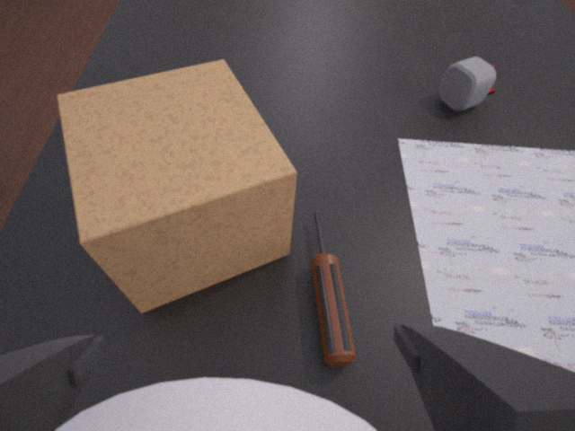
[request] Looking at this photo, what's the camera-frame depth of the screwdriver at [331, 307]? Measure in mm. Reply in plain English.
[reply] Relative to the camera, the screwdriver at [331, 307] sits at a depth of 210 mm.
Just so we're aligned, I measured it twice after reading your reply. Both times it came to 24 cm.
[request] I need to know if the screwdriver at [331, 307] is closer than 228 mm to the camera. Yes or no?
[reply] no
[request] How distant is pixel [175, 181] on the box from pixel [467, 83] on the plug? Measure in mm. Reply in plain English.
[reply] Taking depth into account, pixel [467, 83] on the plug and pixel [175, 181] on the box are 342 mm apart.
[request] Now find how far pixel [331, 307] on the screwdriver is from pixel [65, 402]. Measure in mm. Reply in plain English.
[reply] Going straight from pixel [331, 307] on the screwdriver to pixel [65, 402] covers 168 mm.
